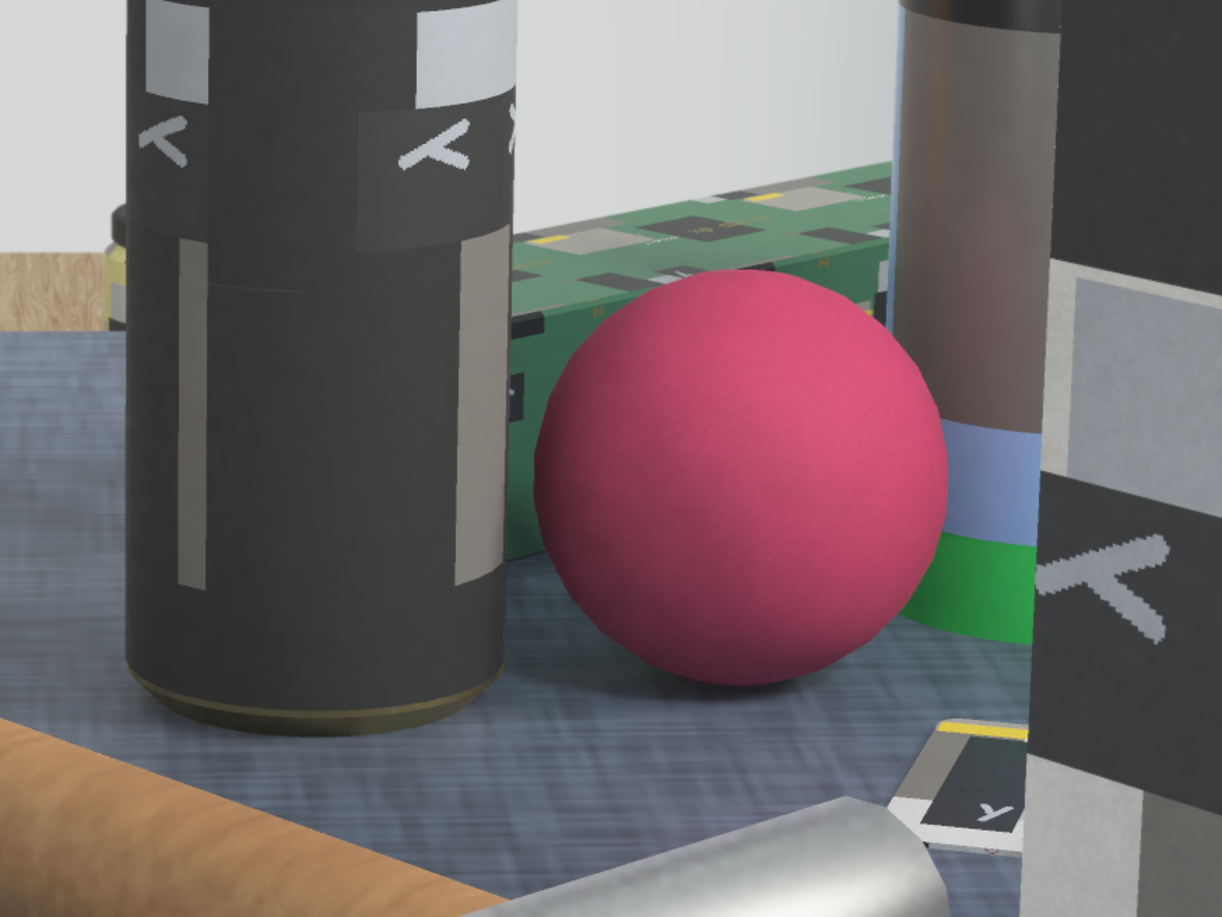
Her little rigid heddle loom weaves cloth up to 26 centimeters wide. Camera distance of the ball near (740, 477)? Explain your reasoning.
Real size ≈ 5.7 cm
Edge pixels: (534, 478), (947, 478)
Size in the image = 947 − 534 = 413 px
Focal length ≈ 4780 px
Depth = focal length × real size ÷ size in the image = 4780 × 5.7 ÷ 413 = 66.0 cm
